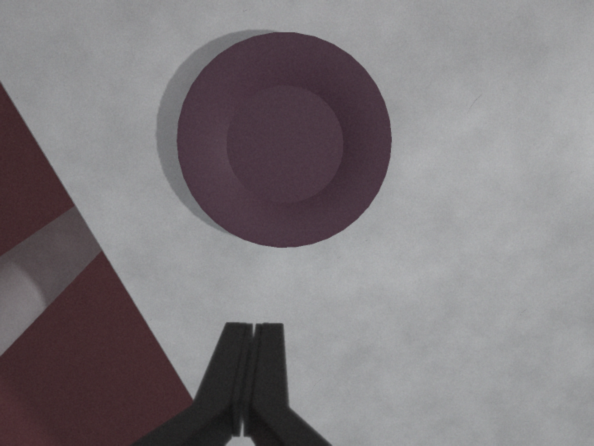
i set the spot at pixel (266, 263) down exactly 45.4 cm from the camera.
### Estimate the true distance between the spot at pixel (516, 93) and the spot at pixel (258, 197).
27.2 cm

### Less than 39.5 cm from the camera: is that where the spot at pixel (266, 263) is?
no

